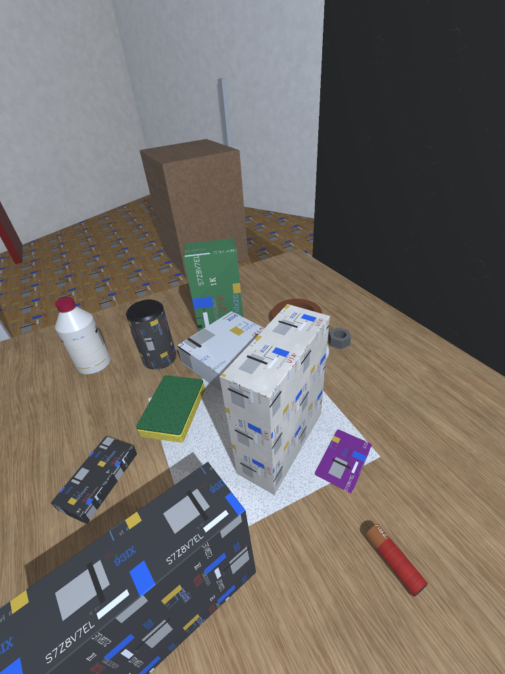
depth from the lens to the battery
about 38 cm
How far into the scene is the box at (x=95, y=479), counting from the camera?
about 47 cm
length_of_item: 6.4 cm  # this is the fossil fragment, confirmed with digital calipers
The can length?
about 13 cm
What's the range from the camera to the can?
about 61 cm
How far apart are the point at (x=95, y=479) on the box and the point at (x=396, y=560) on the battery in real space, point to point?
about 39 cm
